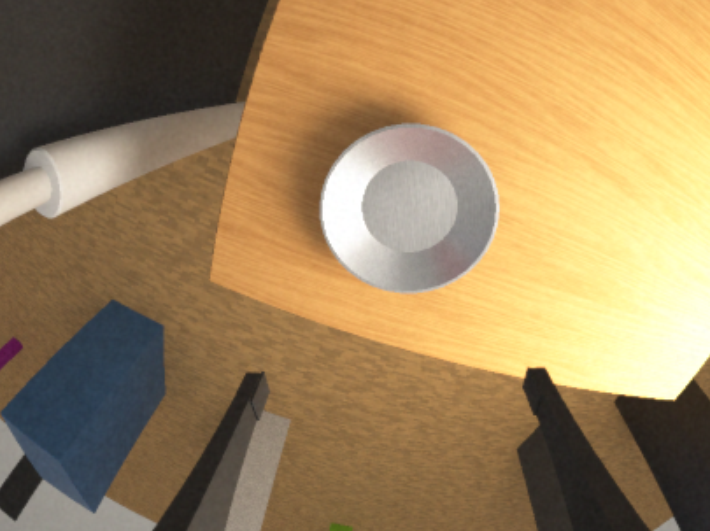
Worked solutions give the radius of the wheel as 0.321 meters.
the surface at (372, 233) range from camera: 0.333 meters
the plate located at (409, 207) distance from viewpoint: 0.318 meters
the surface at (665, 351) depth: 0.377 meters
